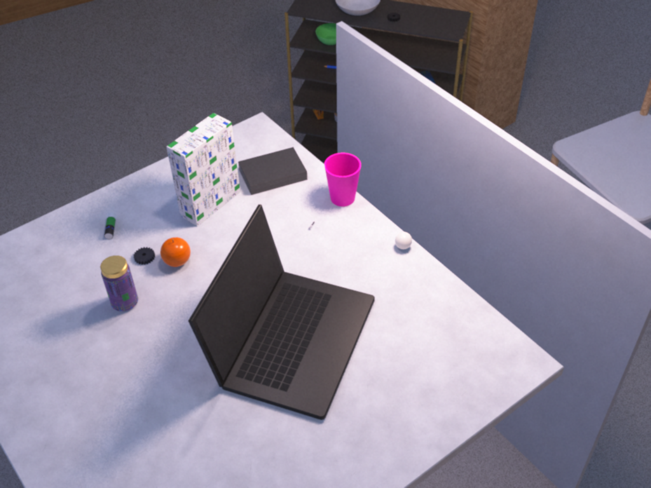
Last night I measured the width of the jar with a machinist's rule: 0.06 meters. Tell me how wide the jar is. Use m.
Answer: 0.06 meters.
